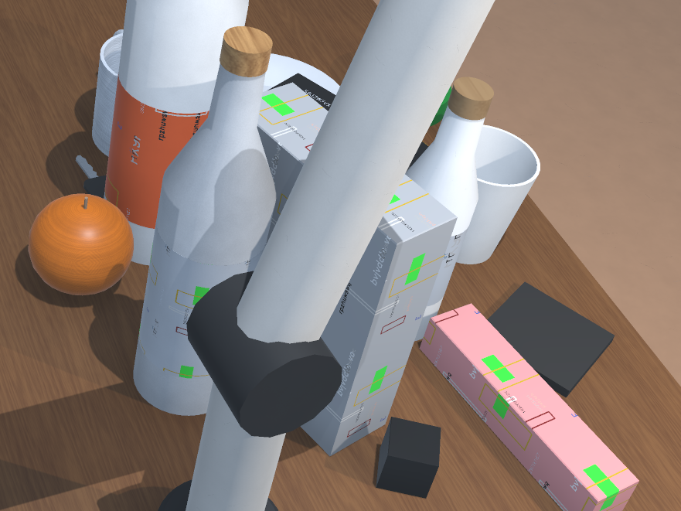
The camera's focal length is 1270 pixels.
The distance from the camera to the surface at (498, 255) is 115 centimetres.
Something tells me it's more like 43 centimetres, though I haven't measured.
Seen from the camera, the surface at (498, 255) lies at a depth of 115 centimetres.
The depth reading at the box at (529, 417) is 96 centimetres.
